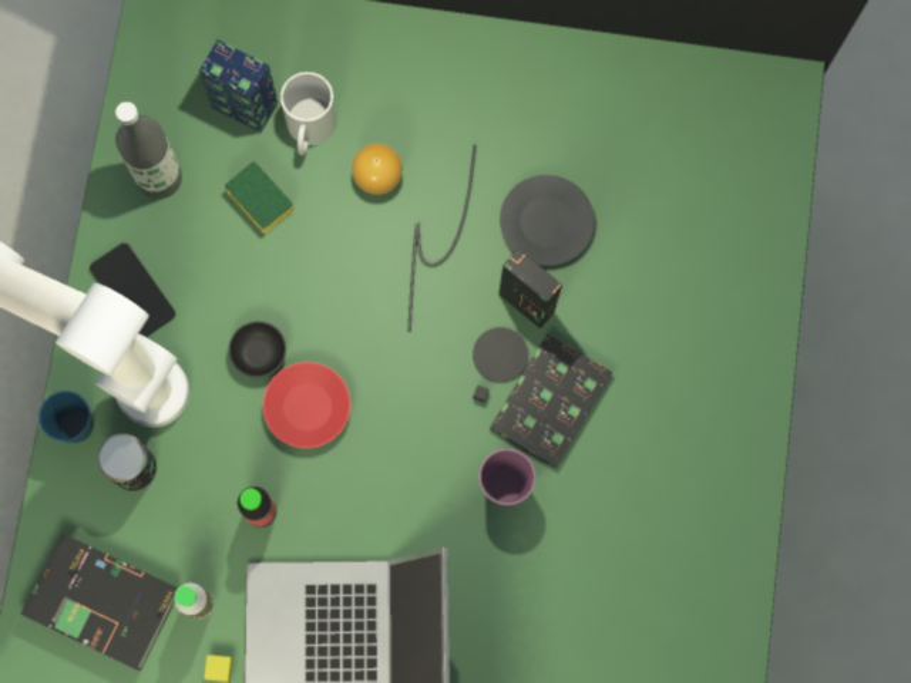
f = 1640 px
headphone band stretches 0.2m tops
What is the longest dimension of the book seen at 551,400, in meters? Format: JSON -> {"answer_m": 0.2}
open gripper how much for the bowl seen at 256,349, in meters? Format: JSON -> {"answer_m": 0.1}
